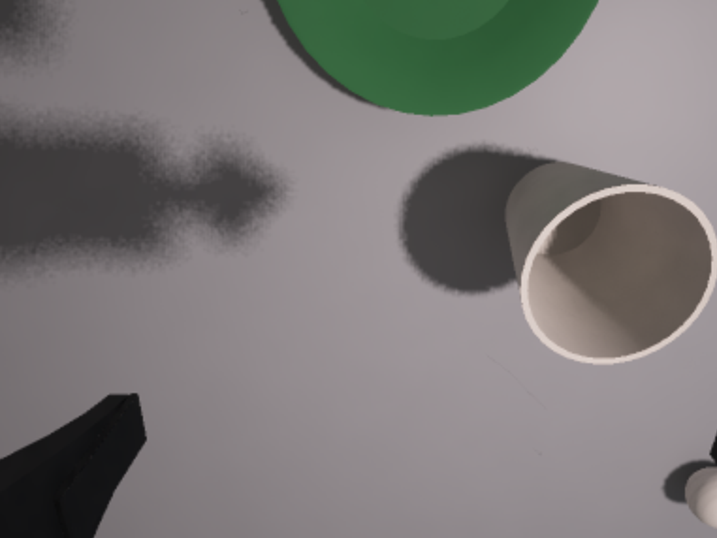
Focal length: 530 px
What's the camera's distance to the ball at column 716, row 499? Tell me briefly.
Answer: Depth: 35.4 cm.
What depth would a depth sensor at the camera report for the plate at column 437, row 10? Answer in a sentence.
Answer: The plate at column 437, row 10 sits about 27.5 cm away.
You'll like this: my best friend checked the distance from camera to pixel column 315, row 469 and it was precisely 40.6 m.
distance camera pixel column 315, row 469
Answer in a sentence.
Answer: It looks closer to 40.6 cm, so I'd double-check that 40.6 m.
